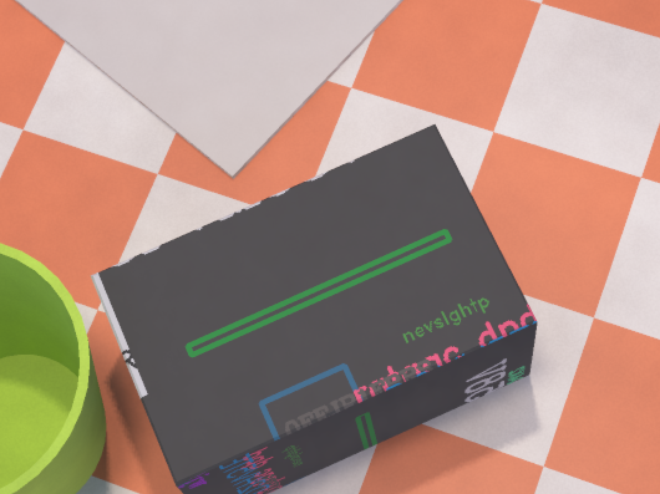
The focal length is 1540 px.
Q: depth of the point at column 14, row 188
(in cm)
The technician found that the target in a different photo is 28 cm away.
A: 56.4
